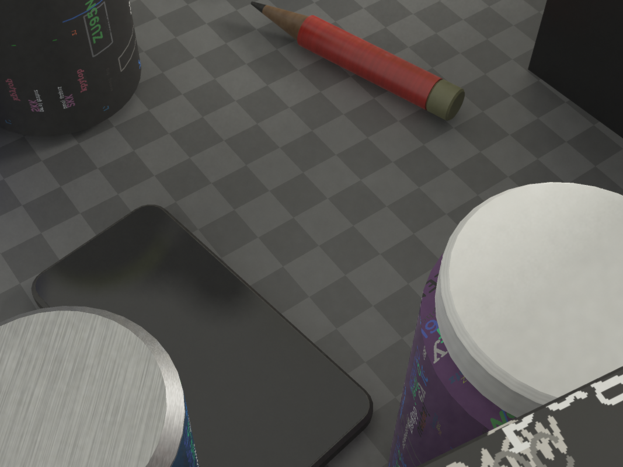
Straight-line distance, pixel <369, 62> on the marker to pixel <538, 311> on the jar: 0.25m.
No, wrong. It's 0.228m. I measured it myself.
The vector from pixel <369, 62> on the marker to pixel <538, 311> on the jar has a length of 0.228m.
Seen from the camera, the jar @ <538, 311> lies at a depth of 0.208m.
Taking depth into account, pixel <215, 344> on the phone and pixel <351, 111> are 0.137m apart.
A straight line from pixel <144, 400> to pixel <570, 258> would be 0.105m long.
